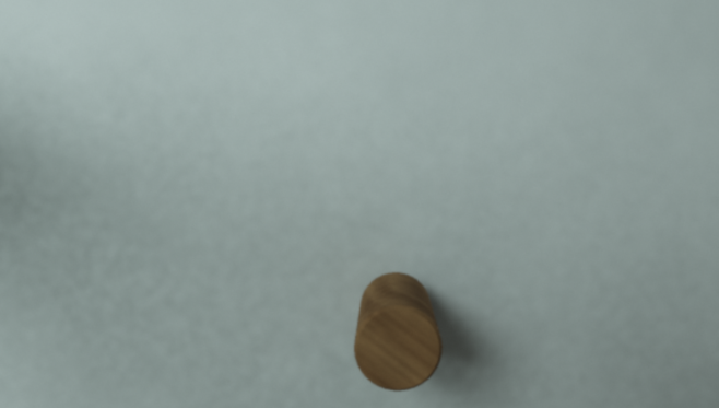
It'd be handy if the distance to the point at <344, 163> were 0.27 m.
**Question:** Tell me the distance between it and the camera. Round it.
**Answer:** Around 0.3 m

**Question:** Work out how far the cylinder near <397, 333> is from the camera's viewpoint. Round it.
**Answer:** Around 0.24 m

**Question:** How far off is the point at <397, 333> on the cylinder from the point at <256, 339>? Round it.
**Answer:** Around 0.1 m

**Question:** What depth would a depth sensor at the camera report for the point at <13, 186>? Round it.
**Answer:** Around 0.31 m

